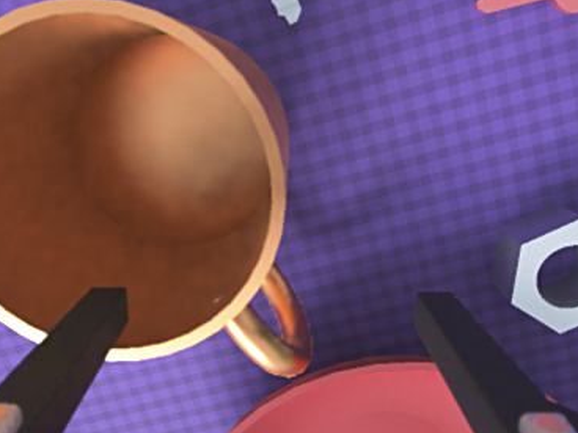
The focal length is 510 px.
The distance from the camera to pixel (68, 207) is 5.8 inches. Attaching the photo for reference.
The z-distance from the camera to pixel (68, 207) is 5.8 inches.
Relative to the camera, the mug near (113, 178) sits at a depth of 6.3 inches.
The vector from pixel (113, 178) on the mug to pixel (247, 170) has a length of 1.7 inches.
